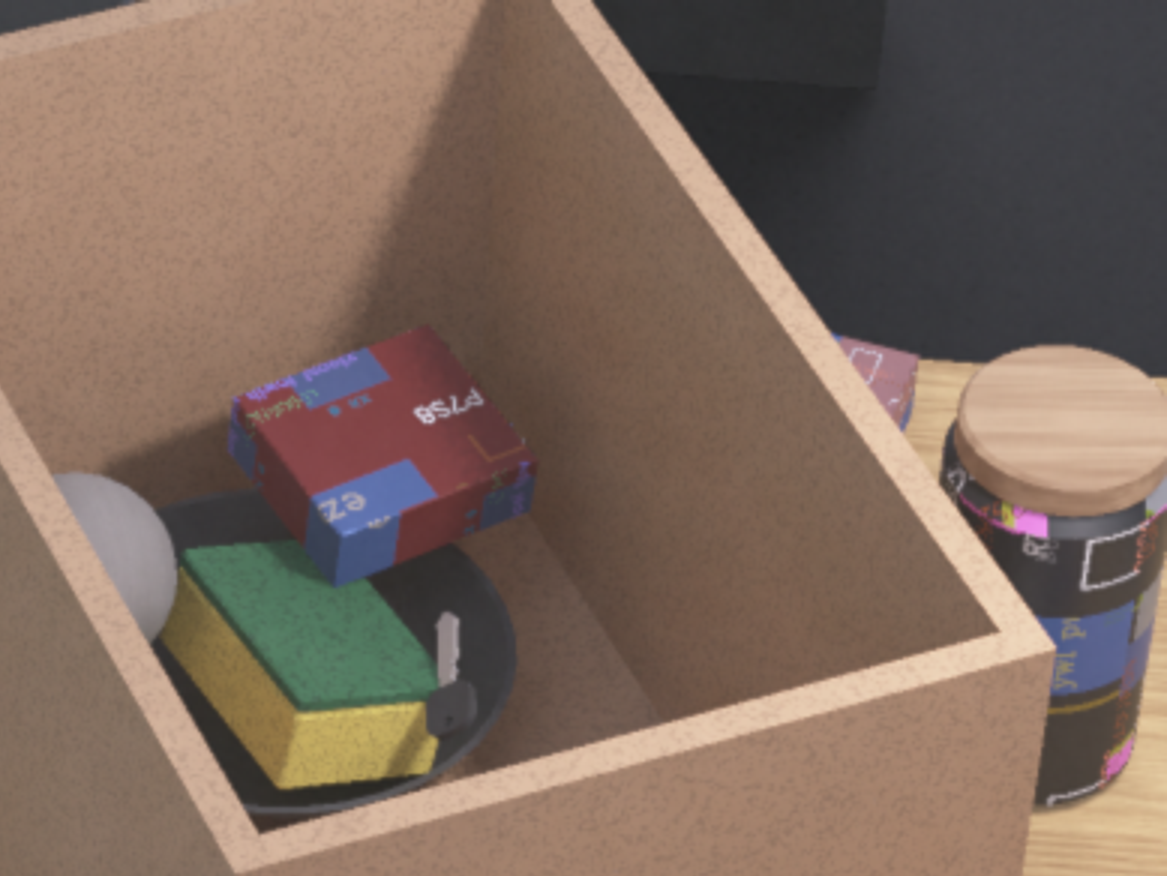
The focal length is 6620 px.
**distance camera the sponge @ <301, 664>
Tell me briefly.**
In camera coordinates, the sponge @ <301, 664> has a depth of 2.15 m.

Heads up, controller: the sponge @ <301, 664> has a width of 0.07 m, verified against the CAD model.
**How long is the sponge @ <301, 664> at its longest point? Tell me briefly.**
The overall length of the sponge @ <301, 664> works out to 0.1 m.

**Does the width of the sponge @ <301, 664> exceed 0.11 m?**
No.

